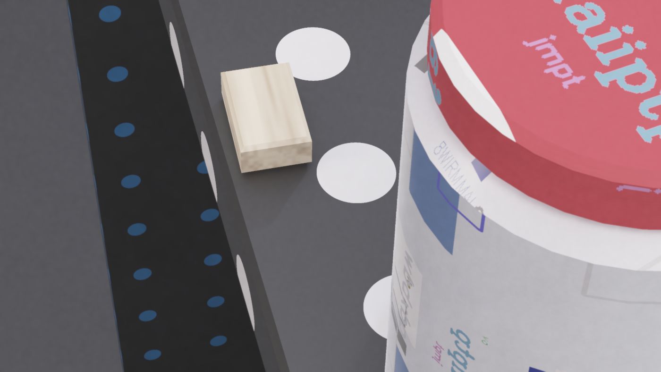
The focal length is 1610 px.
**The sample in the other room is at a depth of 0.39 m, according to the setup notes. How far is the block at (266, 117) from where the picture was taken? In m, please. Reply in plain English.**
The distance between the lens and the block at (266, 117) is 0.444 m.

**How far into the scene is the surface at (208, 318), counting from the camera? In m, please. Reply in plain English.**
The surface at (208, 318) has a depth from the camera of 1.266 m.

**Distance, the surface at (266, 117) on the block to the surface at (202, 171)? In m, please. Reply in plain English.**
Straight-line distance, the surface at (266, 117) on the block to the surface at (202, 171): 0.69 m.

